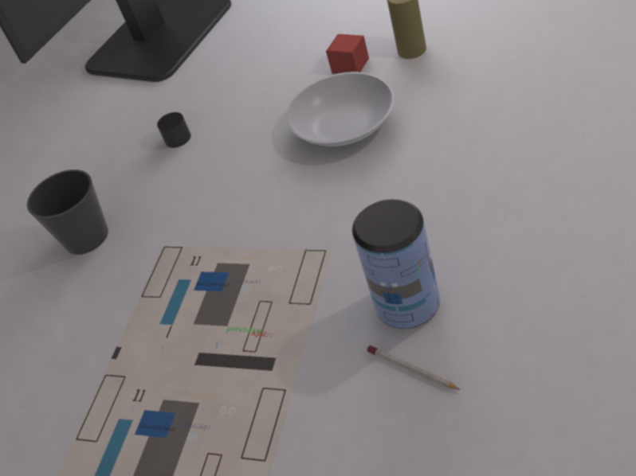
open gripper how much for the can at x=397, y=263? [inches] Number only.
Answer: 2.5
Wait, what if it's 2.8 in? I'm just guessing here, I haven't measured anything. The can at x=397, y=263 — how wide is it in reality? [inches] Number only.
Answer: 2.5
